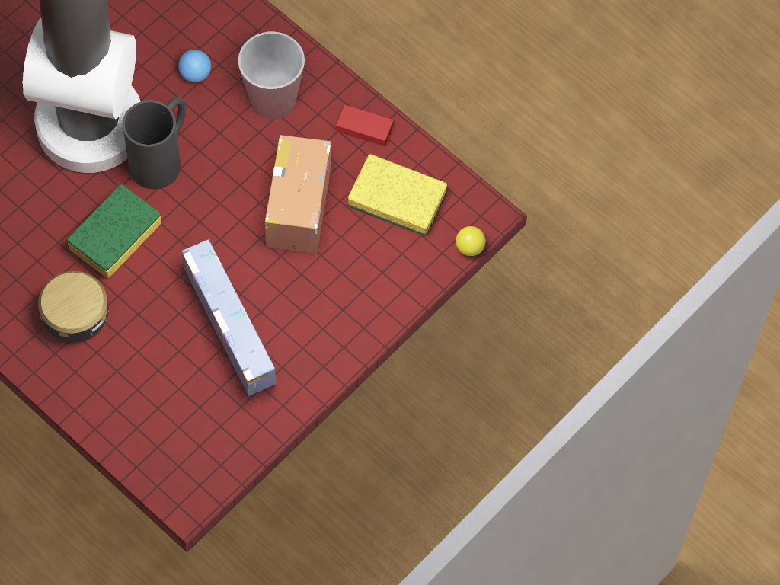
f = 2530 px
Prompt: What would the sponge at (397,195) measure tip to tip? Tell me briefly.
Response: 0.11 m end to end.

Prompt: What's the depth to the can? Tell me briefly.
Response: Estimated at 3.13 m.

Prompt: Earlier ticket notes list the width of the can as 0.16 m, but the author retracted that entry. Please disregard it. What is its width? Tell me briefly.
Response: roughly 0.08 m

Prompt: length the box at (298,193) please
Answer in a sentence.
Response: It measures roughly 0.14 m.

